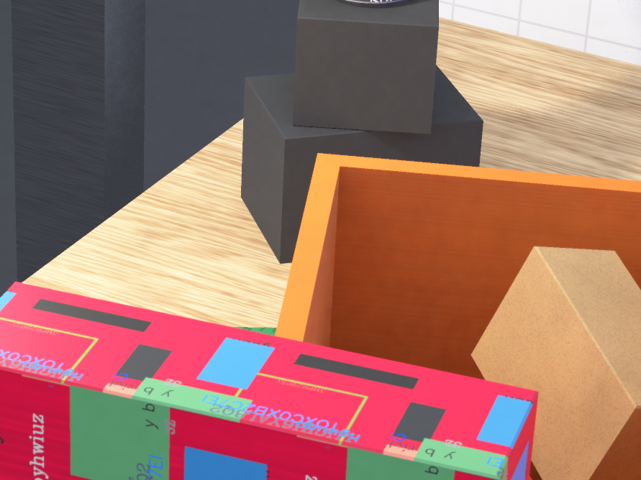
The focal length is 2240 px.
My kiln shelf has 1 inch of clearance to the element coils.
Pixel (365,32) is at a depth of 53 inches.
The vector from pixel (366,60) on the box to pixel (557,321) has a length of 16 inches.
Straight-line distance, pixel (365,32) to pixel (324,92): 2 inches.
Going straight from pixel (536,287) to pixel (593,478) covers 4 inches.
